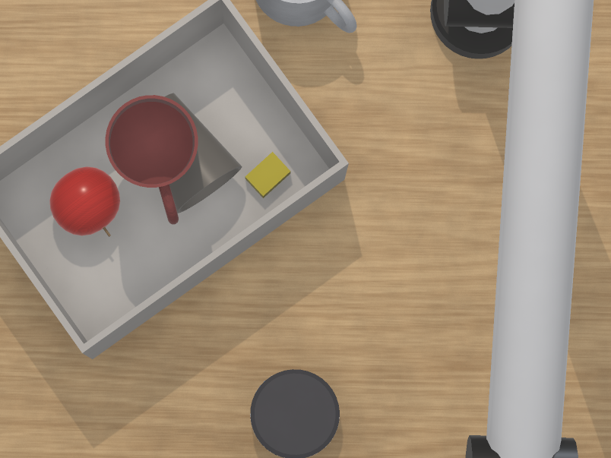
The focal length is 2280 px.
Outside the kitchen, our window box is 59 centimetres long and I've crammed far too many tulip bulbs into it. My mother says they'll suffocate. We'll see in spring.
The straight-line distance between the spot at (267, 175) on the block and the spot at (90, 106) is 18 centimetres.
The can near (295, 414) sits 216 centimetres from the camera.
